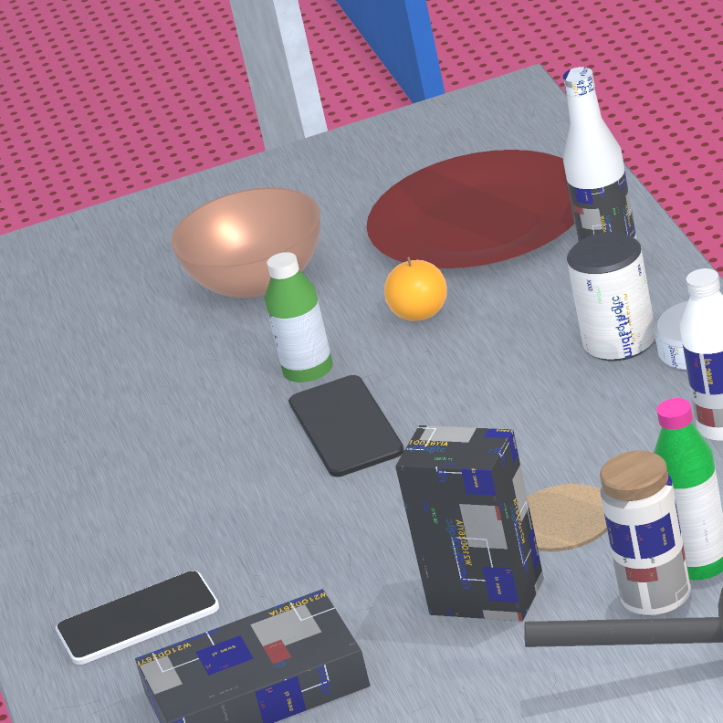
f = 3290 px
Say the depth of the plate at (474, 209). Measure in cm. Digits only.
357
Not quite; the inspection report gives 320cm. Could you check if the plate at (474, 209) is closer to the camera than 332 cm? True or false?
true
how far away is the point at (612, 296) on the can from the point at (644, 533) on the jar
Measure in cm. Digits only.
38
